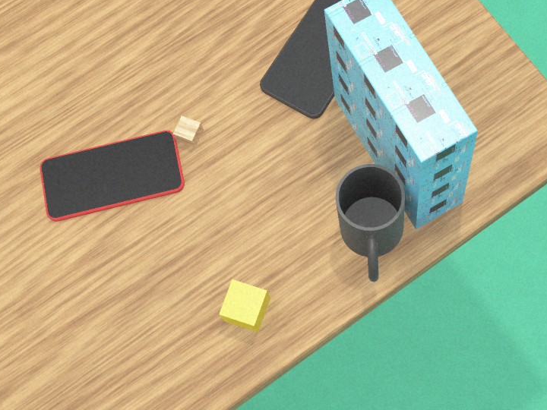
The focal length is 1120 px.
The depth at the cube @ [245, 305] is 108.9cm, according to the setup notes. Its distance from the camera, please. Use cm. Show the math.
Distance from the camera = 108.9 cm (your figure)
Answer: 108.9 cm
